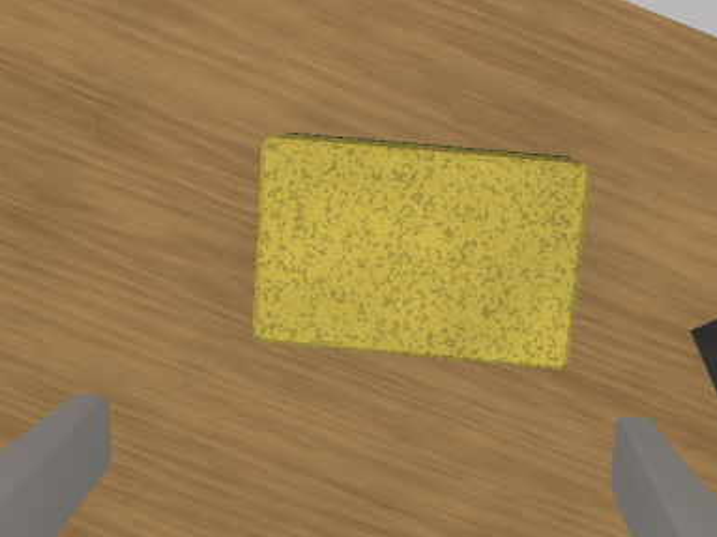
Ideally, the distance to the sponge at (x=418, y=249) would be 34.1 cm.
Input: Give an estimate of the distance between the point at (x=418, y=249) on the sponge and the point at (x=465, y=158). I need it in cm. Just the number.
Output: 3.5
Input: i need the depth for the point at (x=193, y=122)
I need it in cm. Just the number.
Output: 28.6
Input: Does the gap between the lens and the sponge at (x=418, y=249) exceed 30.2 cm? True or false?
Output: False.
